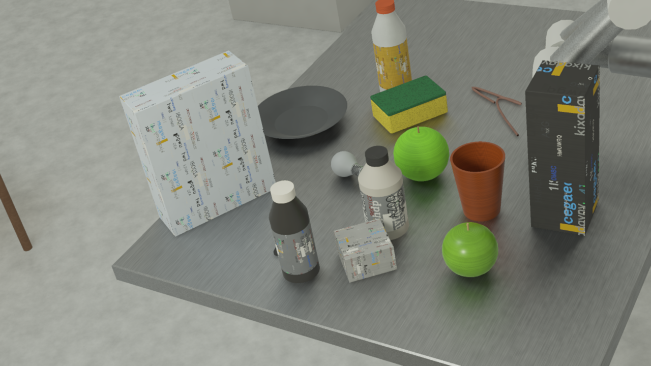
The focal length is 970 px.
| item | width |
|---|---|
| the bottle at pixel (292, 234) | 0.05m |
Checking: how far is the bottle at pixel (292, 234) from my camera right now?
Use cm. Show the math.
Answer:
Physical size ≈ 5.0 cm (as stated)
Endpoints: (273, 236), (311, 227)
Size in the image = √((311 − 273)² + (236 − 227)²) = 39 px
Depth = focal length × physical size / size in the image = 970 × 5.0 / 39 = 124.4 cm
